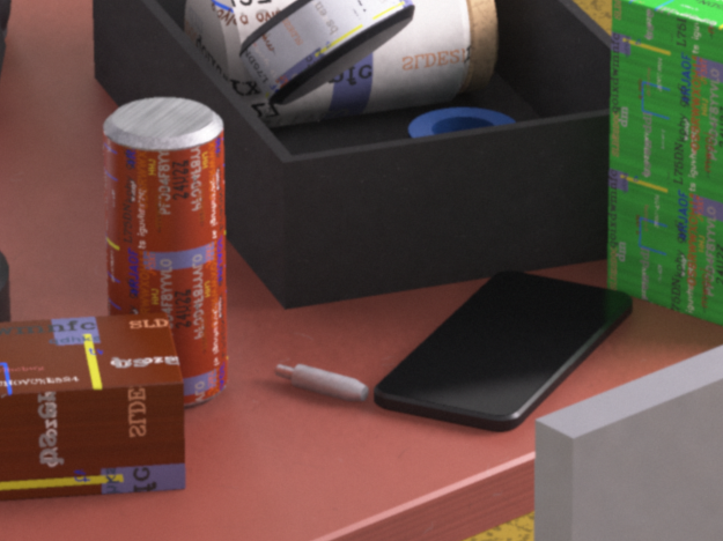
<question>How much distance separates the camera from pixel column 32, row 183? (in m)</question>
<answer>about 2.64m</answer>
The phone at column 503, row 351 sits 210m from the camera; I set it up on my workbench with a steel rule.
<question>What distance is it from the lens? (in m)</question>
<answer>It looks closer to 2.45m, so I'd double-check that 210m.</answer>
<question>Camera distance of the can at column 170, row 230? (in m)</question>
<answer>about 2.37m</answer>
